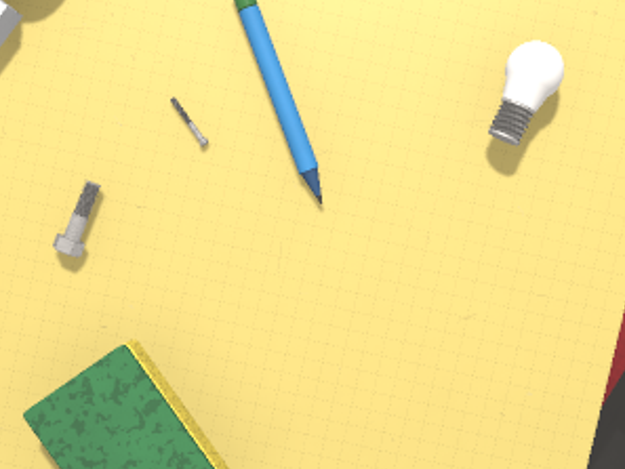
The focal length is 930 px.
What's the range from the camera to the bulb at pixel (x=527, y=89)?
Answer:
423 millimeters
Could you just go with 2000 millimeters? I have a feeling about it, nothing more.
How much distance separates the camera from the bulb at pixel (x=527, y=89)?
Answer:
423 millimeters
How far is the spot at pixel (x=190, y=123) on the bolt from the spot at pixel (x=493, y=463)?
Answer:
222 millimeters
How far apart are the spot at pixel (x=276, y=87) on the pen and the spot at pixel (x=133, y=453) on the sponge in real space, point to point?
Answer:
184 millimeters
